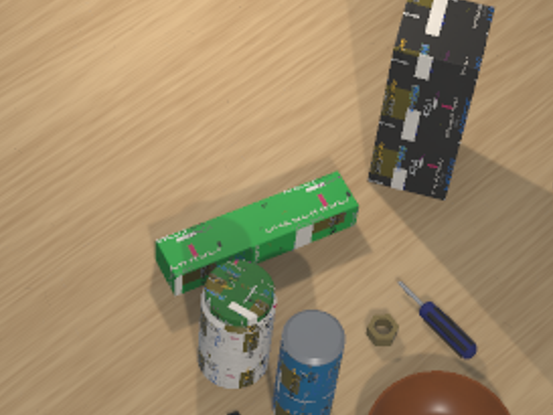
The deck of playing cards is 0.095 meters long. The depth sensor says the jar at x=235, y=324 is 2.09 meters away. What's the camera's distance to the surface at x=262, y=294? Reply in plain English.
Depth: 2.1 meters.
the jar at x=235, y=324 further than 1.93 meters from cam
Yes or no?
Yes.
